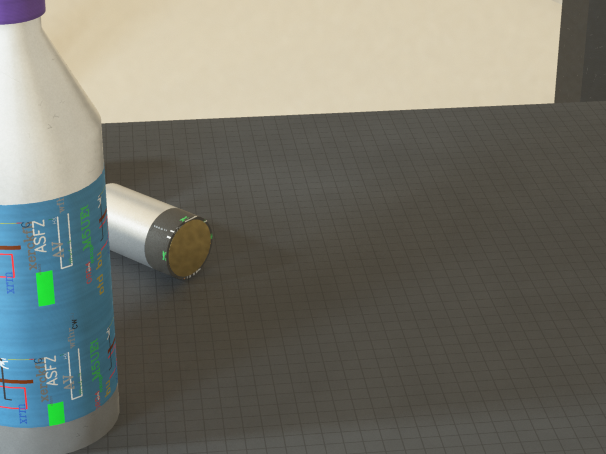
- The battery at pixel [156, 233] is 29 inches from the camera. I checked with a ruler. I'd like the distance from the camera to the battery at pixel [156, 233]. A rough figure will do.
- 29 inches
